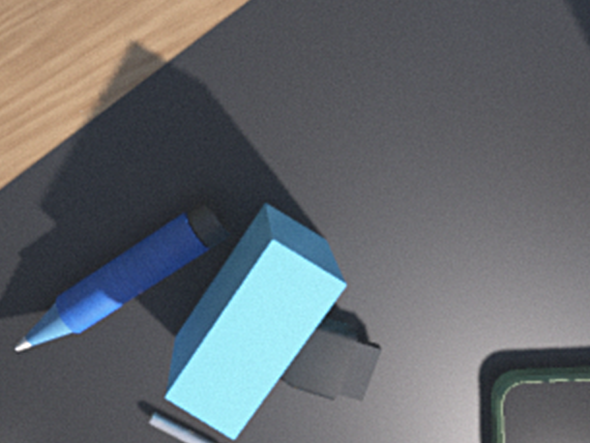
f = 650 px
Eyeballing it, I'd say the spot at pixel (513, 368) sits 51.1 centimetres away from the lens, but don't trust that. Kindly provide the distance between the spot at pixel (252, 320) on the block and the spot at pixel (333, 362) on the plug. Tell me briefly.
About 5.8 centimetres apart.
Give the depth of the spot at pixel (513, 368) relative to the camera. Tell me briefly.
Estimated at 29.8 centimetres.
